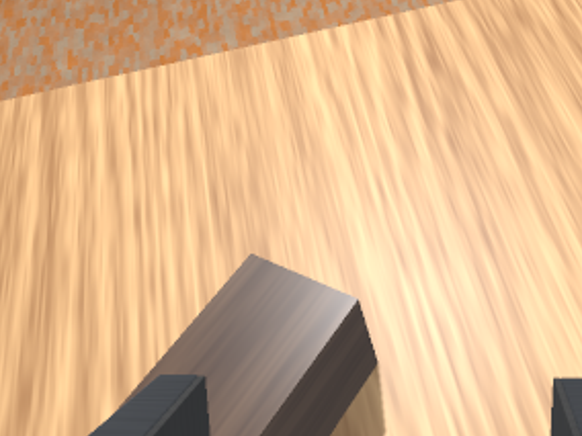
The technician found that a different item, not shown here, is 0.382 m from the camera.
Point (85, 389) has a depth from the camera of 0.244 m.
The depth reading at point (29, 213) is 0.304 m.
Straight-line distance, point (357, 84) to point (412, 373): 0.142 m.
